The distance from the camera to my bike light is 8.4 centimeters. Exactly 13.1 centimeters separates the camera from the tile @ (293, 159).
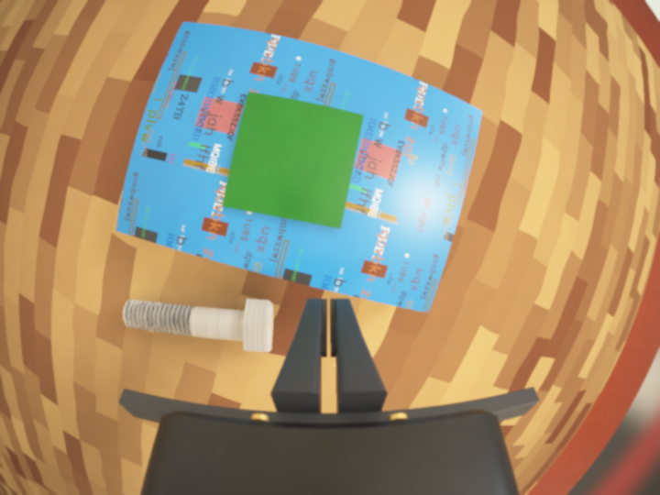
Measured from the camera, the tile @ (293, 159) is 13.1 centimeters away.
